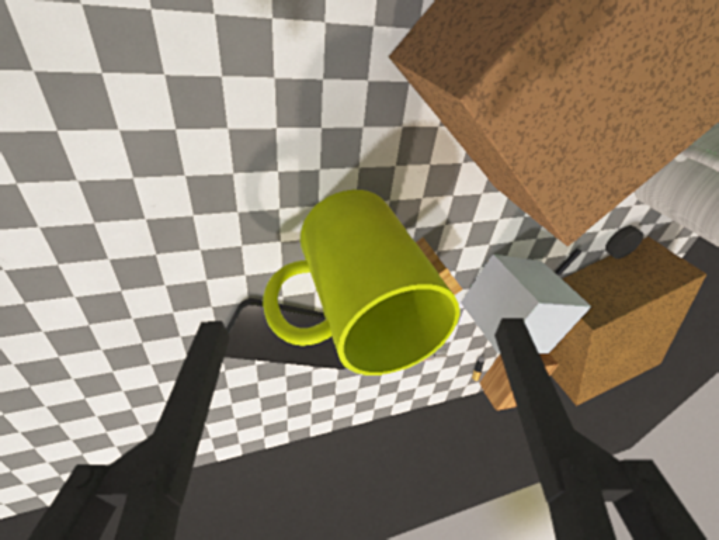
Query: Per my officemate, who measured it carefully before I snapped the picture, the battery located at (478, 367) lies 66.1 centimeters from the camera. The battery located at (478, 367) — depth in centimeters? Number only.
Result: 66.1
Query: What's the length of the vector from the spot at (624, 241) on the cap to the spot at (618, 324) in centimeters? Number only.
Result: 12.1
